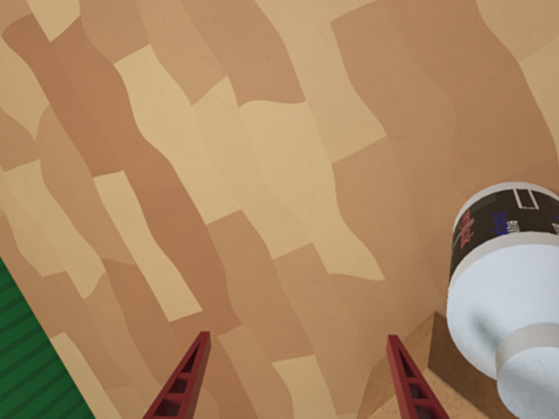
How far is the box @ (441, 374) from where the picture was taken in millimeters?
237 mm
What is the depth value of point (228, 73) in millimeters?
292 mm
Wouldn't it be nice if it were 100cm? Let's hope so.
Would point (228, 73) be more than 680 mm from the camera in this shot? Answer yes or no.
no
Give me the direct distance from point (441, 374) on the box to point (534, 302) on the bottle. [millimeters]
99 mm
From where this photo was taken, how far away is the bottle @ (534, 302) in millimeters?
154 mm
